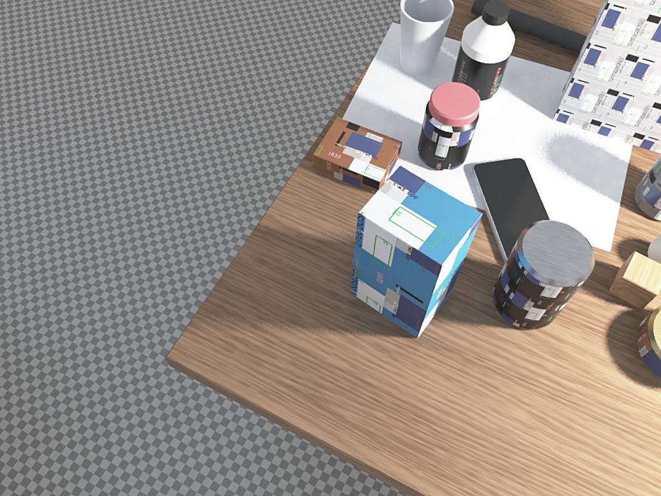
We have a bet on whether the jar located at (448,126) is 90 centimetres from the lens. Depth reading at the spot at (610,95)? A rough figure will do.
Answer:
76 centimetres
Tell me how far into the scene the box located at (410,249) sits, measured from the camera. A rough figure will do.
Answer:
55 centimetres
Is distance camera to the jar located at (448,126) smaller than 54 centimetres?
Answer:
no
